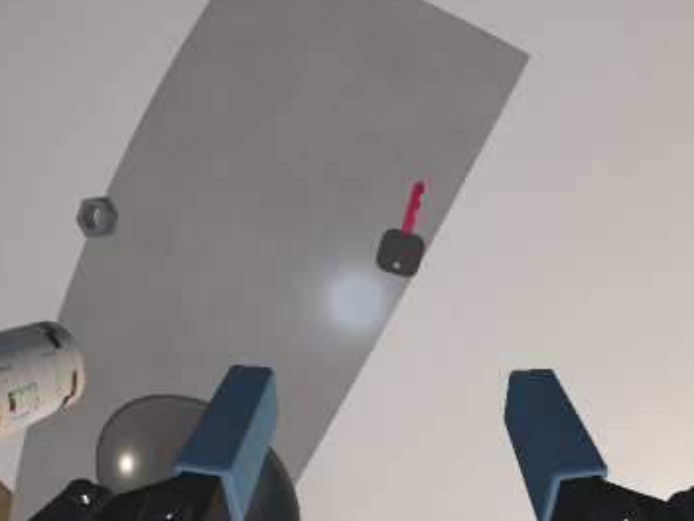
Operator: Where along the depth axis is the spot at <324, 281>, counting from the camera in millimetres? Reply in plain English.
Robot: Looks like 307 mm.
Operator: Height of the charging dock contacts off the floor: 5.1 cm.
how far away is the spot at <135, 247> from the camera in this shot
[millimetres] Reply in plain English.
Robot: Maybe 323 mm.
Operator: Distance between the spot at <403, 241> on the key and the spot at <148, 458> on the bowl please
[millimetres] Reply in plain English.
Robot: ~237 mm
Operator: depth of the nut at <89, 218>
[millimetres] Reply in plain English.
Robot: Around 322 mm.
